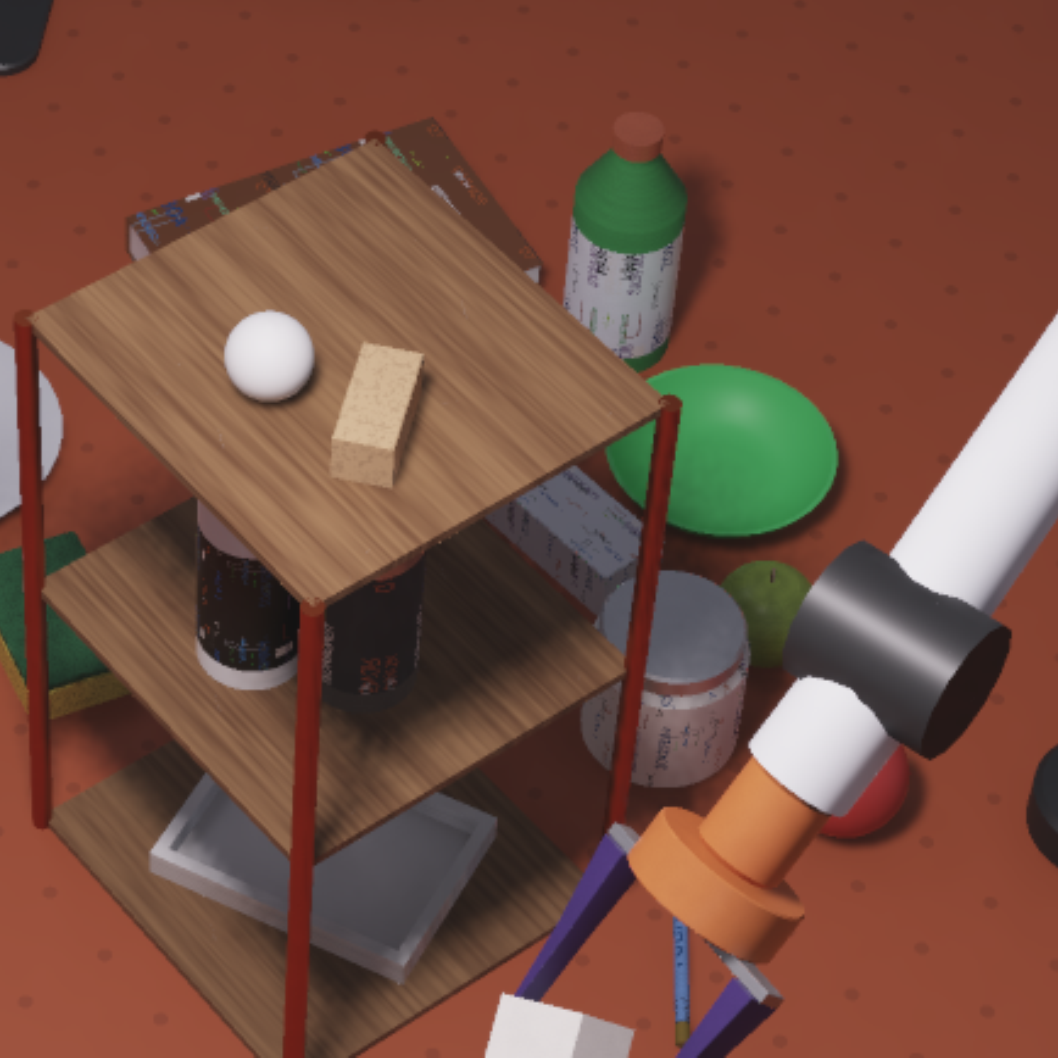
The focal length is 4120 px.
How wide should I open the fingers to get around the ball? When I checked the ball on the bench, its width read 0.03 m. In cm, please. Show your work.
Physical size ≈ 3.0 cm, as given
No estimate is needed, so the answer is 3.0 cm.
